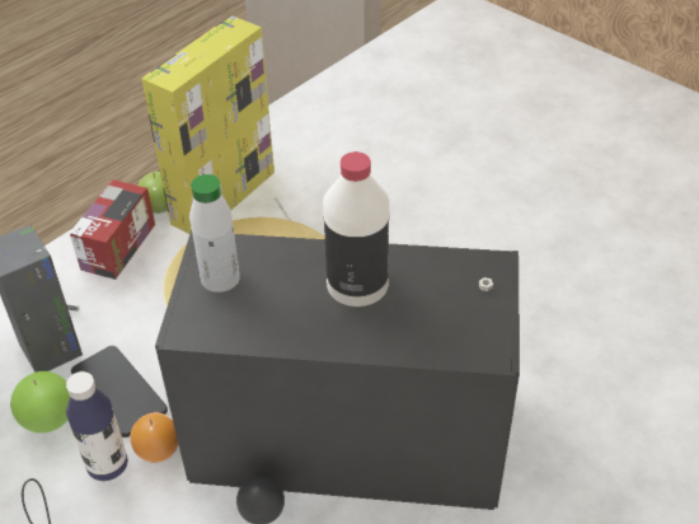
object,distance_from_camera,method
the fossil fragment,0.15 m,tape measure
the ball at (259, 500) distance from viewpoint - 1.146 m
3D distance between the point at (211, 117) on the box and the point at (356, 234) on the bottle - 0.501 m
